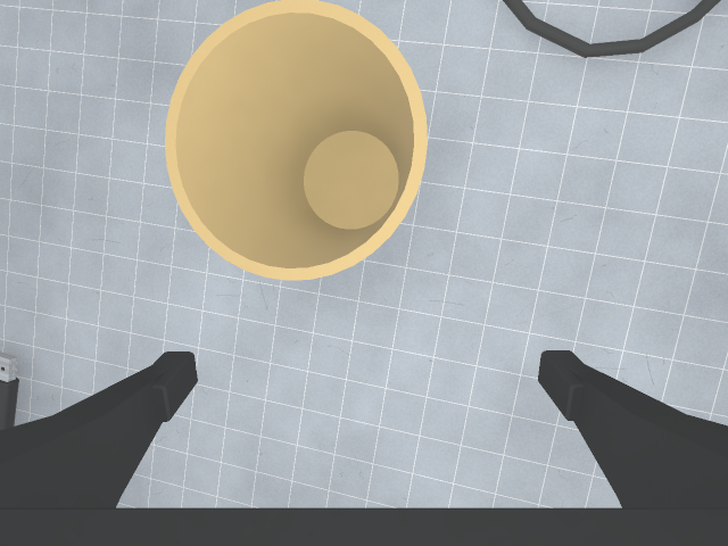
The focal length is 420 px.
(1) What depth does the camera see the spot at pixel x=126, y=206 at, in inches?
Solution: 7.6 inches.
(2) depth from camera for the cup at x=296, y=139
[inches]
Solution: 6.1 inches.
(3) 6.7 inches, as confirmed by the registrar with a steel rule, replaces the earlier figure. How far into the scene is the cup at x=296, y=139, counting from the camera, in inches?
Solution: 6.7 inches.
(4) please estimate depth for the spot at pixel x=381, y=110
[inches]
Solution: 5.7 inches.
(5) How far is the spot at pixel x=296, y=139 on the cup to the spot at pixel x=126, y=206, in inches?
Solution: 4 inches.
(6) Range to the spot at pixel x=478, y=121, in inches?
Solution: 7 inches.
